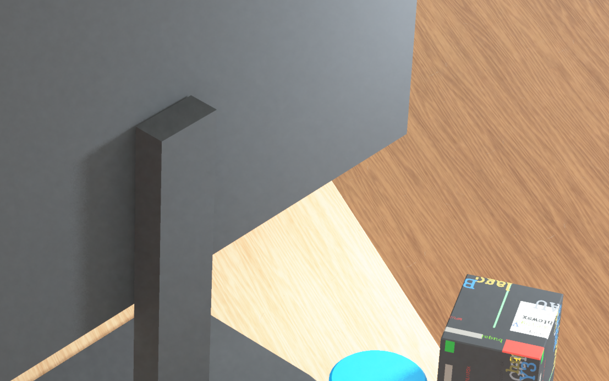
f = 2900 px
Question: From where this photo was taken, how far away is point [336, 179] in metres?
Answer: around 3.92 m

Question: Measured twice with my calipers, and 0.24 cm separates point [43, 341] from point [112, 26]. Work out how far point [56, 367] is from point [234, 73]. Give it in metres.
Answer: around 0.3 m

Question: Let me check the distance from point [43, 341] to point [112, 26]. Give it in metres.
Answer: 0.24 cm can't be right. It looks like about 0.24 m.

